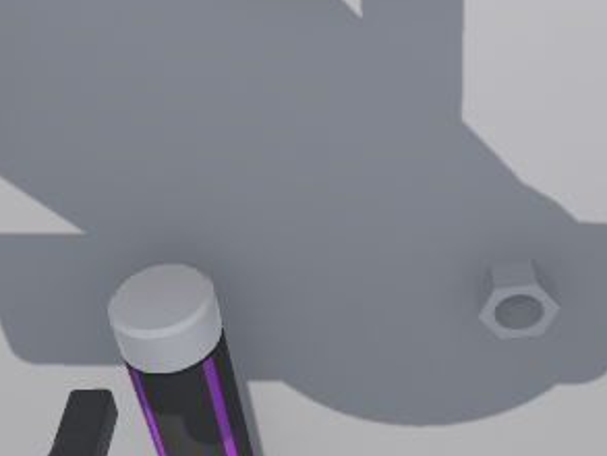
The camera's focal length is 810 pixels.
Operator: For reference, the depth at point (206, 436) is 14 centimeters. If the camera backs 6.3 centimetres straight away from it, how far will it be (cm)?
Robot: 20.3 centimetres
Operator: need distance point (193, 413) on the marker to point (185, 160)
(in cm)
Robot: 4.2 centimetres
